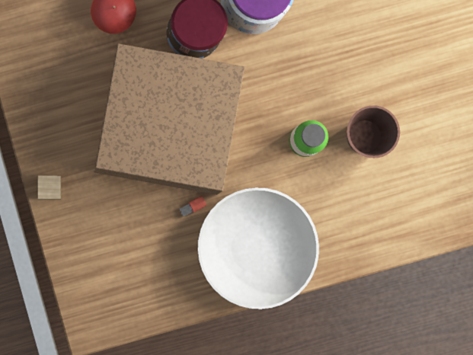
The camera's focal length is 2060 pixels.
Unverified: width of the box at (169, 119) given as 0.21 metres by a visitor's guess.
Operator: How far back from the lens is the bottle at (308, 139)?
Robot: About 2.68 metres.
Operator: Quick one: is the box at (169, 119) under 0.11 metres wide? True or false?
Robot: false
